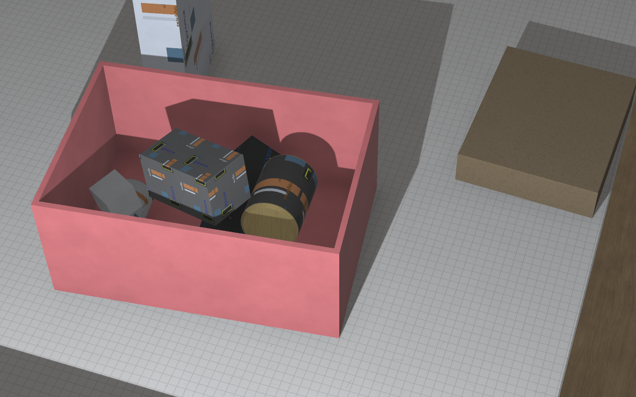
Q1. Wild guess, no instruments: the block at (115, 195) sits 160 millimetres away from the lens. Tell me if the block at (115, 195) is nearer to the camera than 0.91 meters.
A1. no

